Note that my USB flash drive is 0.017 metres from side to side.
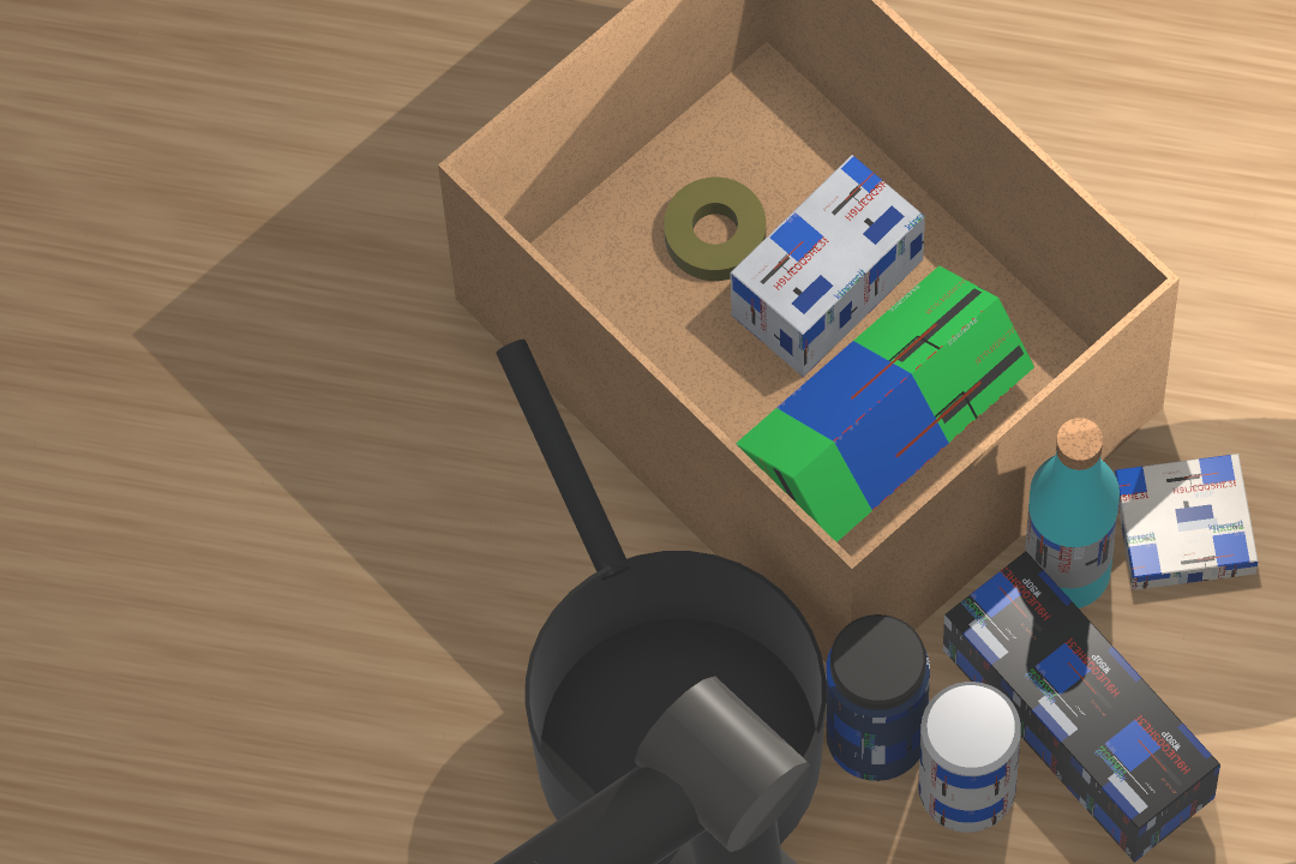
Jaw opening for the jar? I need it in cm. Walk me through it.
Depth ≈ 417.0 cm
Edge pixels: (826, 697), (928, 697)
Size in the image = 928 − 826 = 102 px
Focal length ≈ 6320 px
True size = depth × size in the image ÷ focal length = 417.0 × 102 ÷ 6320 = 6.7 cm
